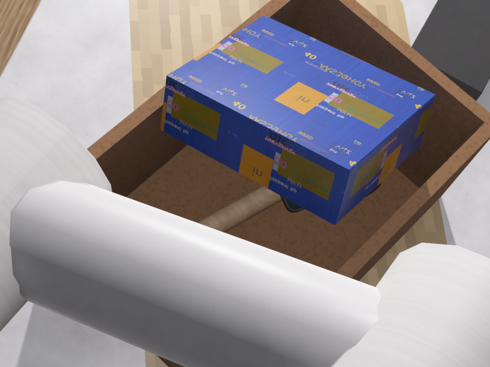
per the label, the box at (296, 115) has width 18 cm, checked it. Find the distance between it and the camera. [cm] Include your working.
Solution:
Physical span = 18.0 cm (as stated)
Edge pixels: (196, 57), (397, 166)
Span in pixels = sqrt((397 - 196)**2 + (166 - 57)**2) = 229 px
Focal length ~ 1020 px
Depth = focal length * physical span / span in pixels = 1020 * 18.0 / 229 = 80.2 cm
